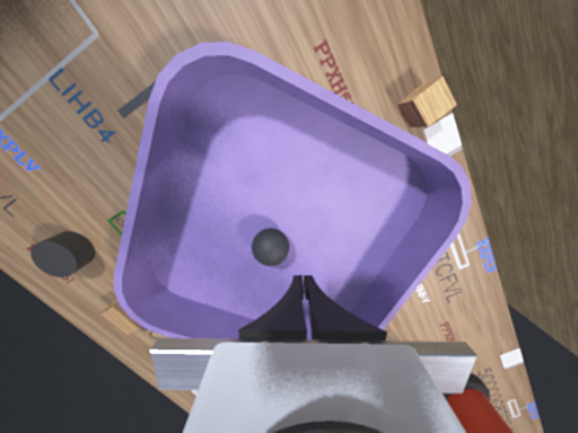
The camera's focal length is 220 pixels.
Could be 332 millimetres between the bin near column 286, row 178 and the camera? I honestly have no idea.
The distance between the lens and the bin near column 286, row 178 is 238 millimetres.
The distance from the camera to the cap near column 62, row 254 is 238 millimetres.
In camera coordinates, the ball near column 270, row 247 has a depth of 222 millimetres.
